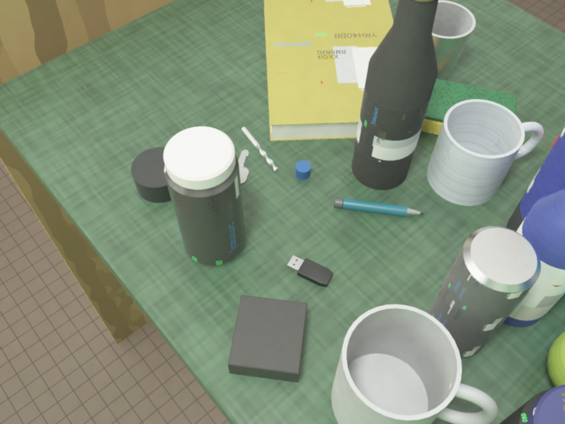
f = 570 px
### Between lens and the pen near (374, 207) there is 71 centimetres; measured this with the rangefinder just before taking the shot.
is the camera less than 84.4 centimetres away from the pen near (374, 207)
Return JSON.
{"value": true}

